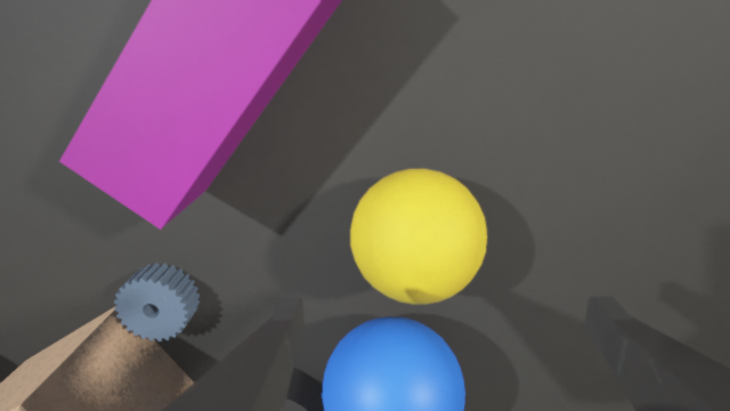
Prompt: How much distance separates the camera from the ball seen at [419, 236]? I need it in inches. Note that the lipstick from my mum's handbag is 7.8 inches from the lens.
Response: 6.2 inches

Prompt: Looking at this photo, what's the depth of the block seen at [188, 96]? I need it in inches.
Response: 5.9 inches

